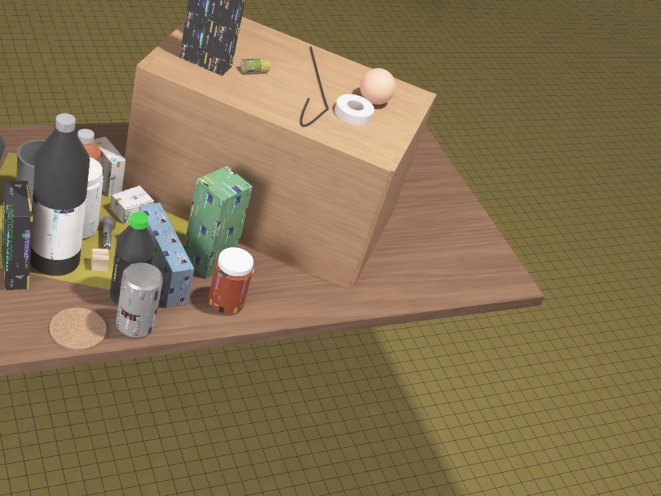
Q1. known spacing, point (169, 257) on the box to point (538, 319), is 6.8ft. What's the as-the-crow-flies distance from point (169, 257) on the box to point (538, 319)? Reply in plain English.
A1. As the crow flies, point (169, 257) on the box to point (538, 319) is 6.8ft.

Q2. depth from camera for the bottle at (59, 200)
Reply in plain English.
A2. Measured from the camera, the bottle at (59, 200) is 6.1ft away.

